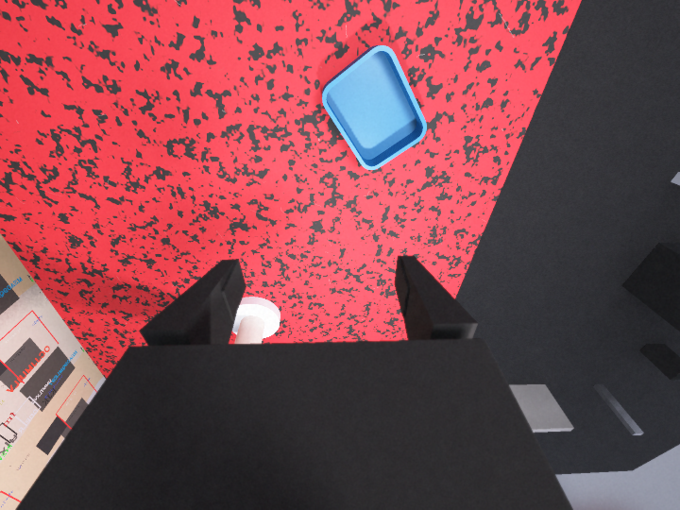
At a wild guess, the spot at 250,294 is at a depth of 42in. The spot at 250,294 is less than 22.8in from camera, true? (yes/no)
Yes.
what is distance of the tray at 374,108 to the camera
Around 12.8in.
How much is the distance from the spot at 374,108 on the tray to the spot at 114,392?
Around 13.2in.
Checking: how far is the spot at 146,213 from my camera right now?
Around 15.2in.
